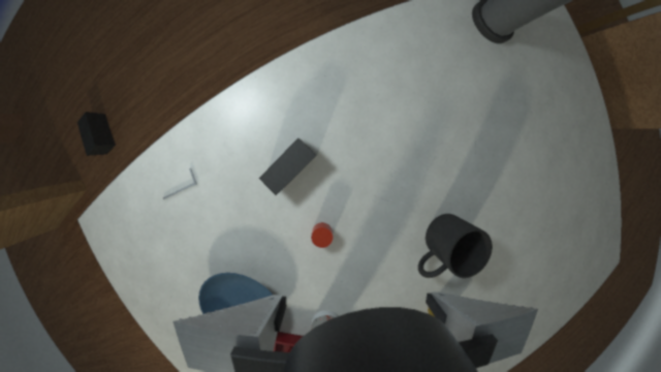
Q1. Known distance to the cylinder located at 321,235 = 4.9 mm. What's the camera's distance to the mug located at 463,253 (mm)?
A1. Estimated at 369 mm.

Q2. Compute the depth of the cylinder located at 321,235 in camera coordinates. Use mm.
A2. About 364 mm, going by the photo. Is 4.9 mm a typo?

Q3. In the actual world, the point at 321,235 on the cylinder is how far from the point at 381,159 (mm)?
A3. It comes to 142 mm.

